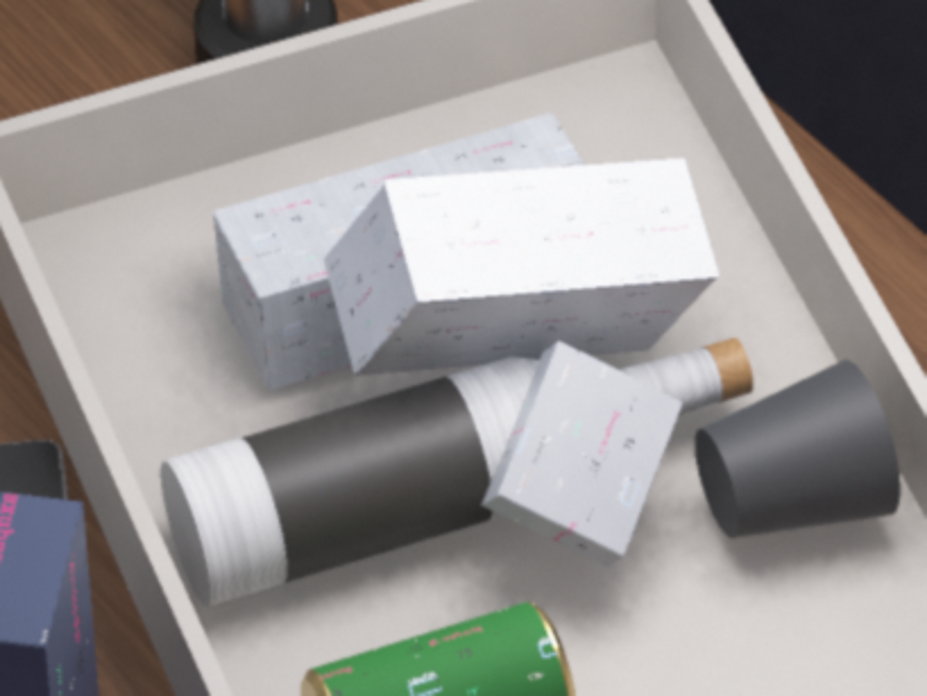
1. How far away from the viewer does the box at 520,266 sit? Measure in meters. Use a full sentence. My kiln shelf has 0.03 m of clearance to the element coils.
The box at 520,266 is at a depth of 2.93 m.
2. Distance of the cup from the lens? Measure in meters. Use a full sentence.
The distance from the camera to the cup is 2.94 m.
